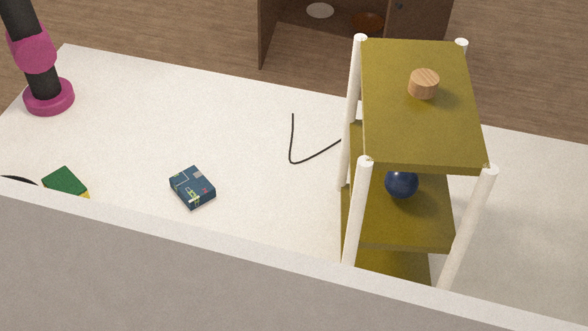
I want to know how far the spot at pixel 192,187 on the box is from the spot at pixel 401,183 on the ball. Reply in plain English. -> Measured point to point, the spot at pixel 192,187 on the box and the spot at pixel 401,183 on the ball are 47.4 cm apart.
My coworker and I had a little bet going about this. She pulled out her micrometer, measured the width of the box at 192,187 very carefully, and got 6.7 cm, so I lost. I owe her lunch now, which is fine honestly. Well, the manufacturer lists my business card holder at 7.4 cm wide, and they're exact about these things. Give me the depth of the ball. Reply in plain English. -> The camera is separated from the ball by 92.5 cm.
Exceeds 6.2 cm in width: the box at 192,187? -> Yes.
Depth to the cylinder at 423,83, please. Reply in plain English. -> In camera coordinates, the cylinder at 423,83 has a depth of 84.3 cm.
